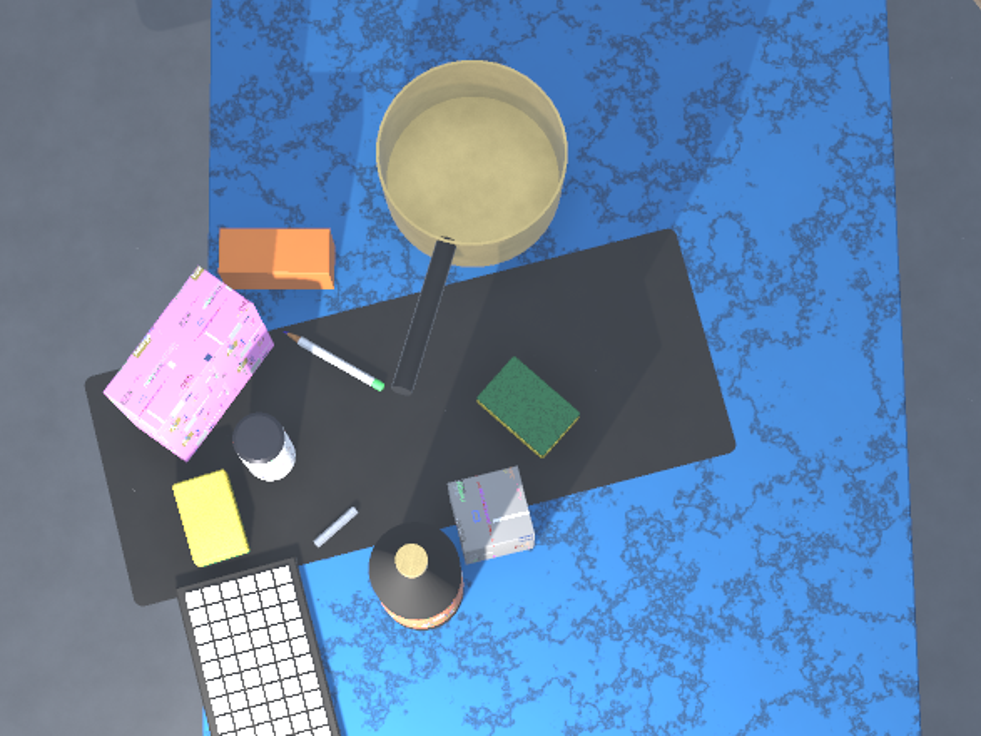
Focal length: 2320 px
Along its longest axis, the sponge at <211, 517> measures 0.09 metres.
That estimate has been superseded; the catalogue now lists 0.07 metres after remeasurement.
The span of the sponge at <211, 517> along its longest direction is 0.07 metres.
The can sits 1.83 metres from the camera.
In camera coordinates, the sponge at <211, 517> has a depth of 1.9 metres.
